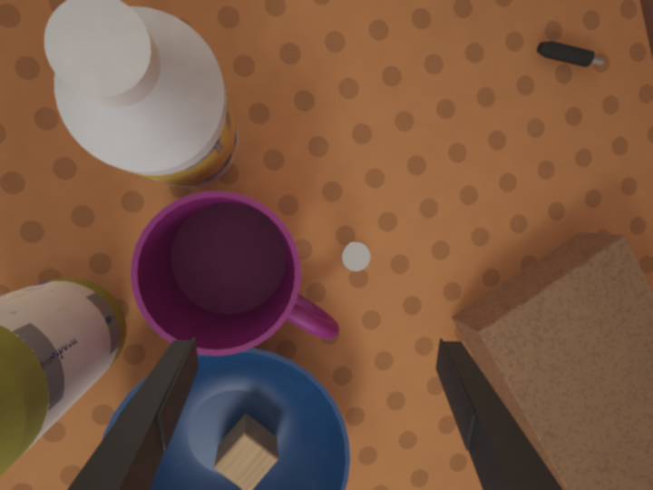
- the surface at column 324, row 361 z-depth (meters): 0.31
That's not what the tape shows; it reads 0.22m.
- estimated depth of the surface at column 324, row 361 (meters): 0.22
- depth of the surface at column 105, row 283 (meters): 0.2
